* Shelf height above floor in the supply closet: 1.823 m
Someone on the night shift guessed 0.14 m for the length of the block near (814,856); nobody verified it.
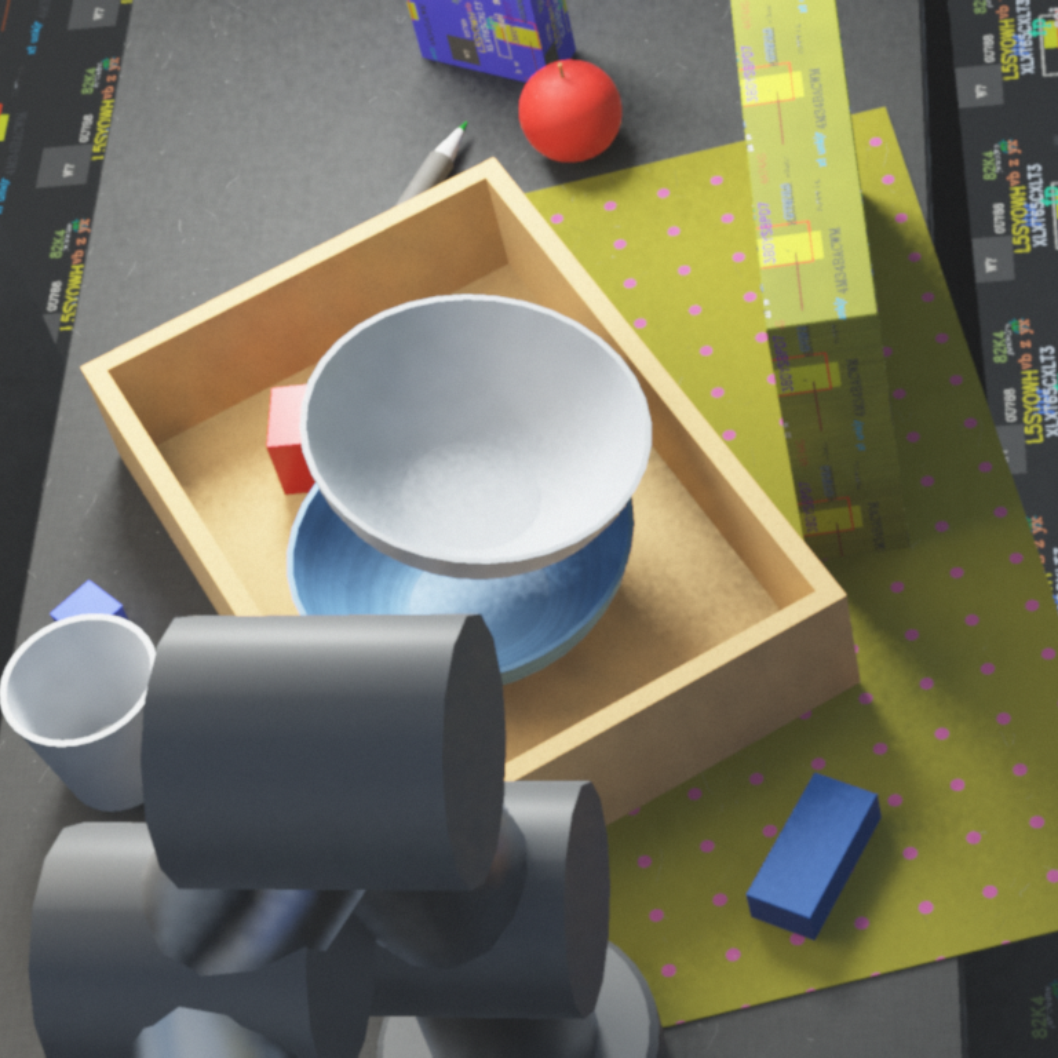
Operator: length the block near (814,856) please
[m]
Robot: 0.08 m
